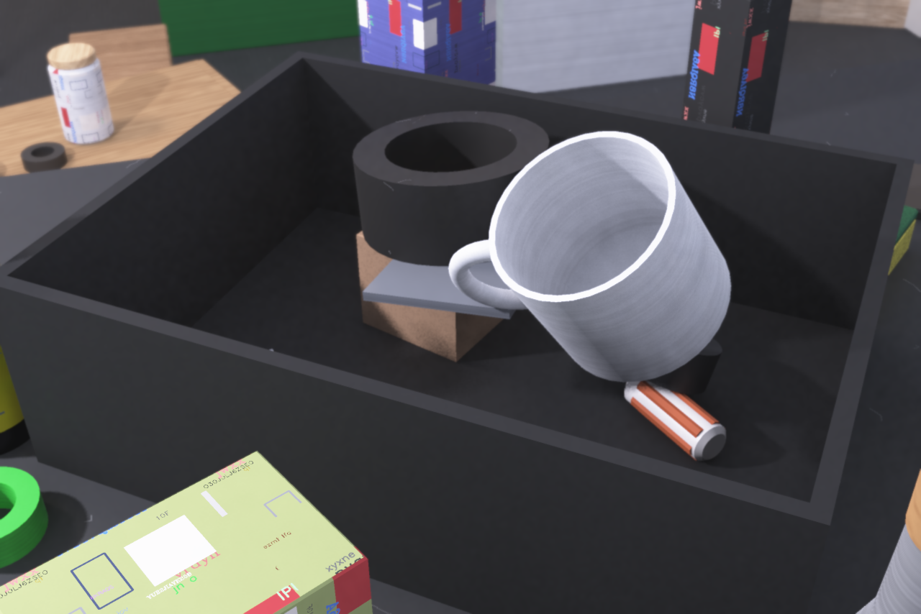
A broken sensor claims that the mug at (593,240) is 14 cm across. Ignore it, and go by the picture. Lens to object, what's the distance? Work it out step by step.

Physical span ≈ 11.8 cm
Edges: (511, 182), (711, 339)
Apparent span = √((711 - 511)² + (339 - 182)²) = 254 px
Focal length ≈ 1110 px
Distance from the camera = focal length × physical span / apparent span = 1110 × 11.8 / 254 = 51.6 cm
